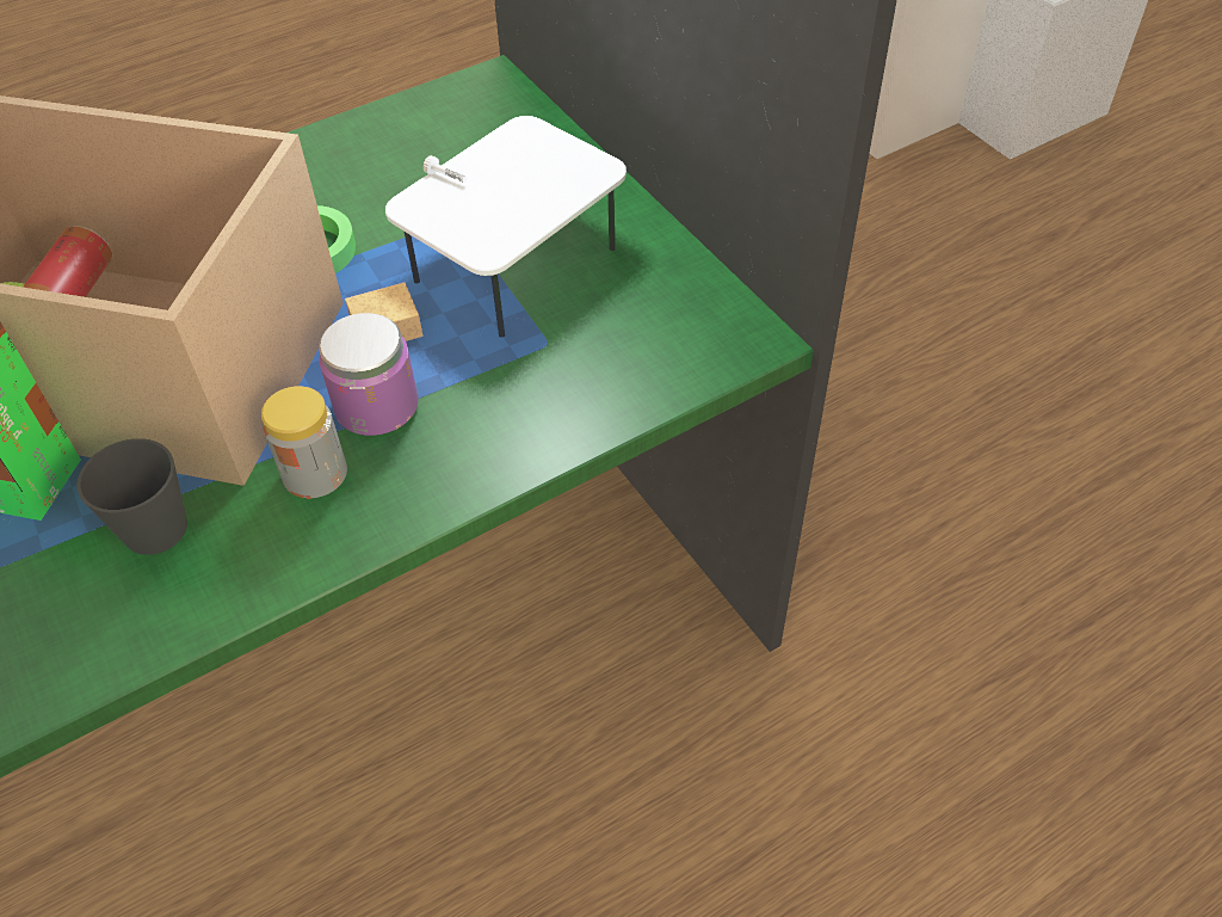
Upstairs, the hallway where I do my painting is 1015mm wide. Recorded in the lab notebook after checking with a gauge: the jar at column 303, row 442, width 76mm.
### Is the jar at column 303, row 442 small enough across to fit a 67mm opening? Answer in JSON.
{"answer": false}

